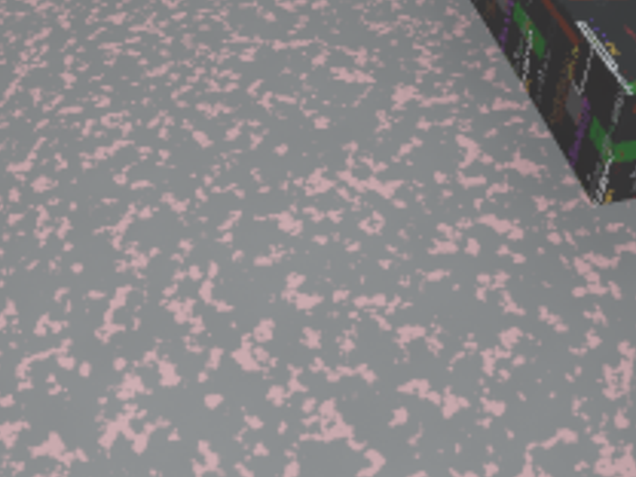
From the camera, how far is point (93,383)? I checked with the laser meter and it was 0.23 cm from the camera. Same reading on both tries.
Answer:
That 0.23 cm doesn't fit this picture. I'd estimate 0.233 m.
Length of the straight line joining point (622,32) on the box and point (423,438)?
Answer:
Close to 0.154 m.
